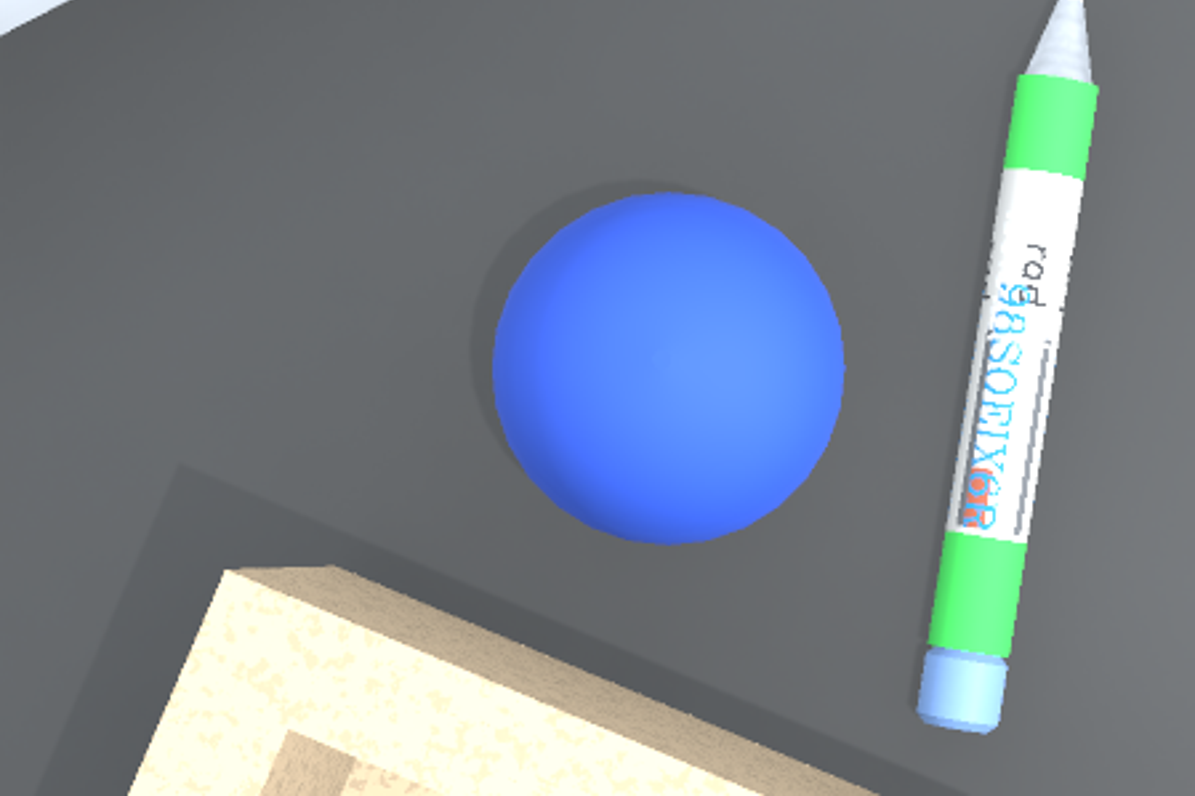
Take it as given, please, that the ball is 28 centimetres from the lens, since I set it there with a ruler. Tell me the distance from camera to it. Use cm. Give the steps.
Distance = 28.0 cm, as given
There's nothing to calculate: the depth is 28.0 cm.
